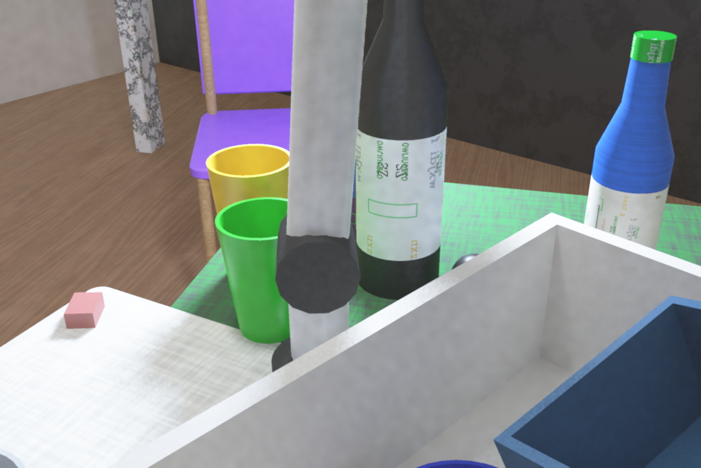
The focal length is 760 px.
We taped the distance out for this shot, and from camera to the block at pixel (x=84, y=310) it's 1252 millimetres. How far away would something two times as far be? 2504 millimetres
